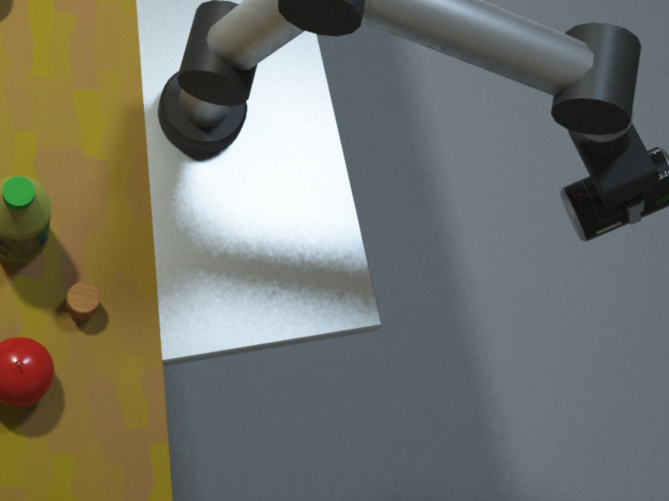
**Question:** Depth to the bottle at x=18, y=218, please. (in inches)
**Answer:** 48.5 in

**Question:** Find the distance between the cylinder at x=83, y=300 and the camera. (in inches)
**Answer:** 51.6 in

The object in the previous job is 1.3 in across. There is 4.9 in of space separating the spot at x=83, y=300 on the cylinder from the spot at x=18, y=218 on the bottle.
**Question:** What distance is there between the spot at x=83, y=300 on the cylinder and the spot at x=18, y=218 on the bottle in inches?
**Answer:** 4.9 in

